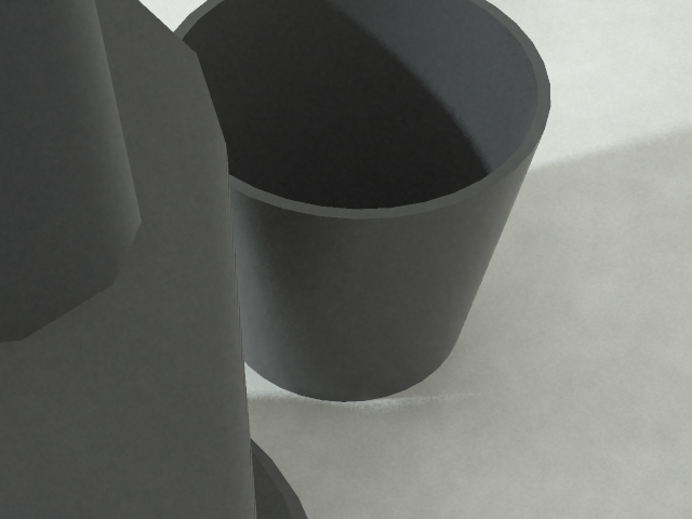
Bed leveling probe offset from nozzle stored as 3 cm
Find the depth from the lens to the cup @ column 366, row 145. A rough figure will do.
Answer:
~43 cm.
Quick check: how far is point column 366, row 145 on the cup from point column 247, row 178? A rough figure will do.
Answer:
~3 cm.
